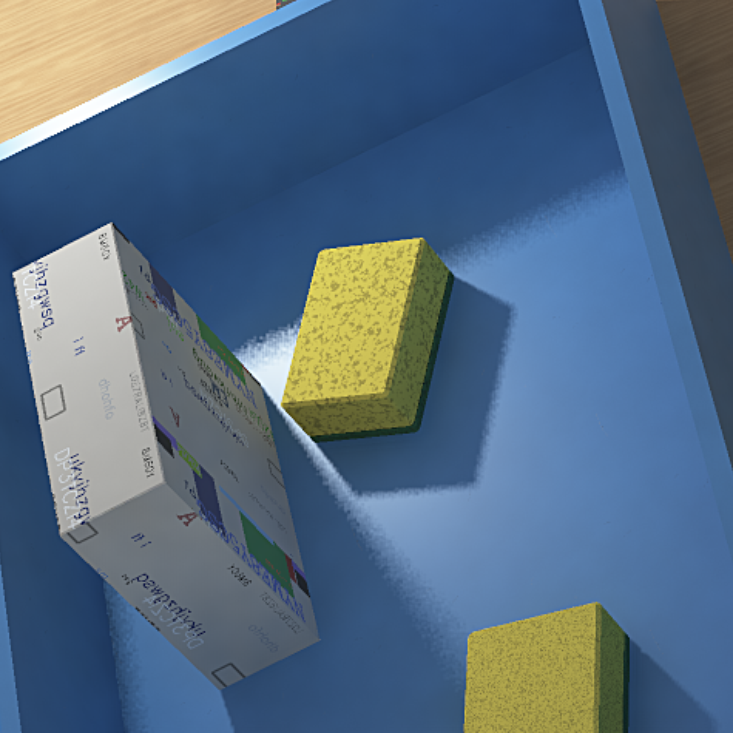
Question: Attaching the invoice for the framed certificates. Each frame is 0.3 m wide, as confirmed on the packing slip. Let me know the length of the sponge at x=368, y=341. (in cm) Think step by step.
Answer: Depth: about 229.7 cm
Opposite edges: (344, 439), (390, 241)
Span in the image = sqrt((390 - 344)^2 + (439 - 241)^2) = 203 px
Focal length: about 4220 px
Physical span = depth * span in the image / focal length = 229.7 * 203 / 4220 = 11.0 cm
